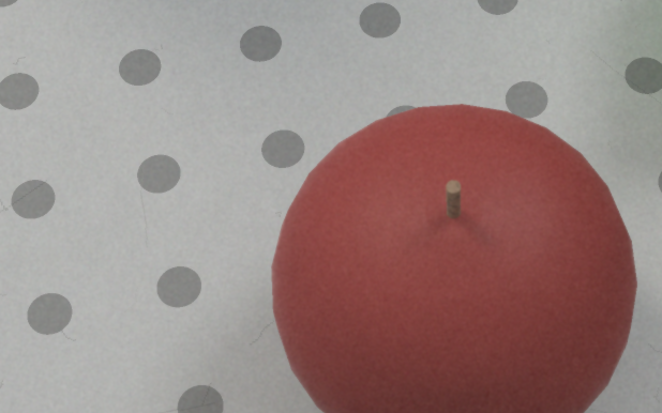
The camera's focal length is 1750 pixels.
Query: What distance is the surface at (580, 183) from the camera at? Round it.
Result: 32 cm
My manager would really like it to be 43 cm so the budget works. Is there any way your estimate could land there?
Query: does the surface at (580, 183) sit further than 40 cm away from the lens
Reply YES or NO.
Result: NO
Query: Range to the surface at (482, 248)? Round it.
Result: 30 cm
